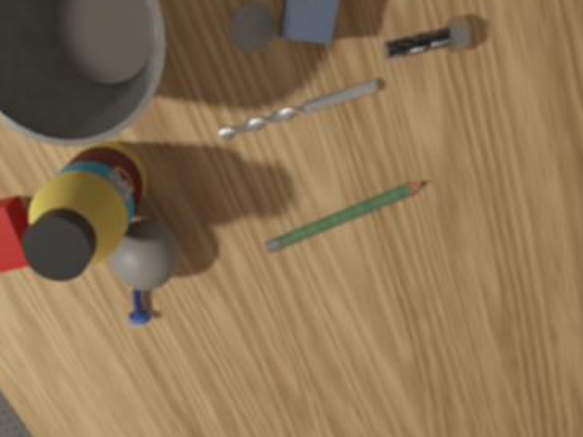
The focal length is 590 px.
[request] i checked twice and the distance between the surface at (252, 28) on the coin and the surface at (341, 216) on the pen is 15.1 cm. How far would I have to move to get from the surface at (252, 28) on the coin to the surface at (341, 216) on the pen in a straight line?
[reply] 15.1 cm
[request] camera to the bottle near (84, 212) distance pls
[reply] 32.5 cm
